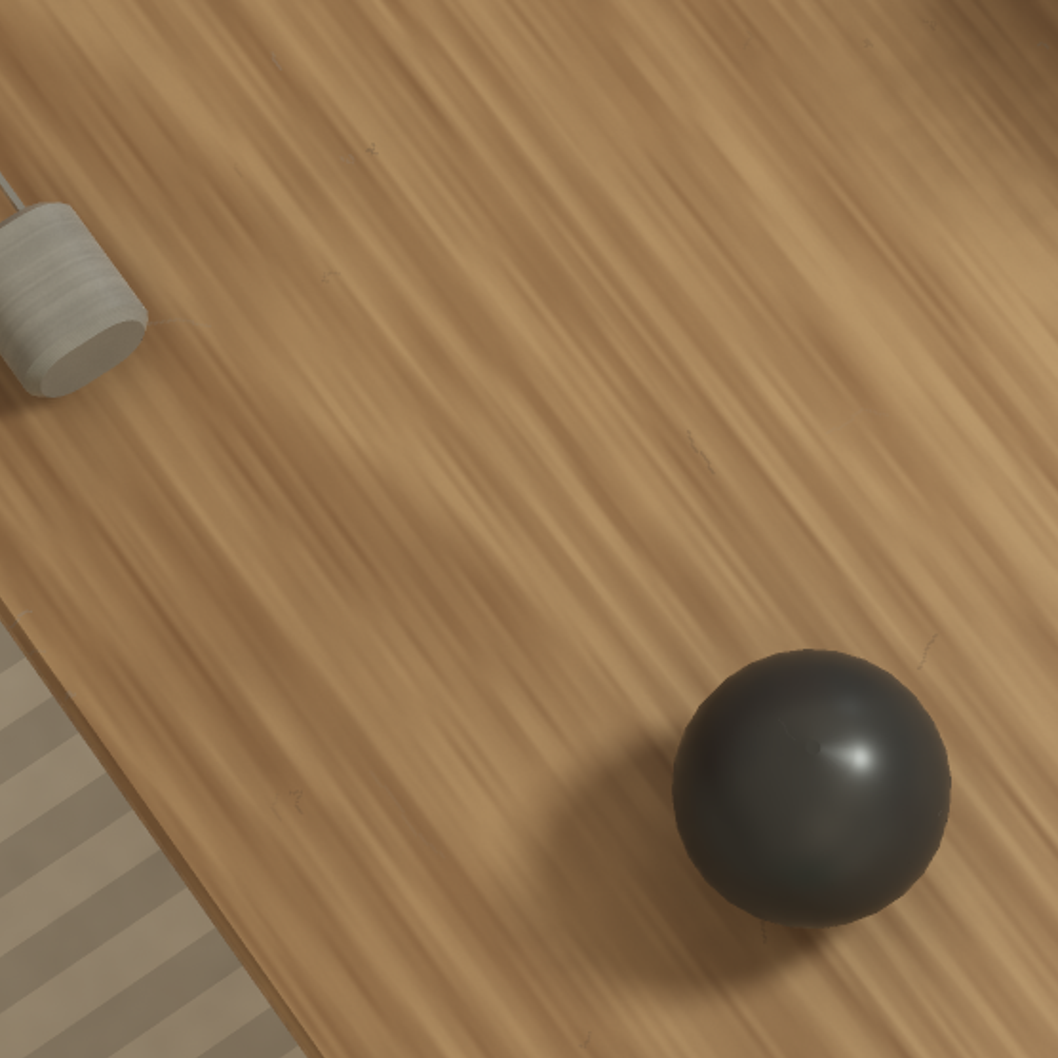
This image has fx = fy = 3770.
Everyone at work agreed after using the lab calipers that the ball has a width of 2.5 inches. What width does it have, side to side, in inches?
2.5 inches.
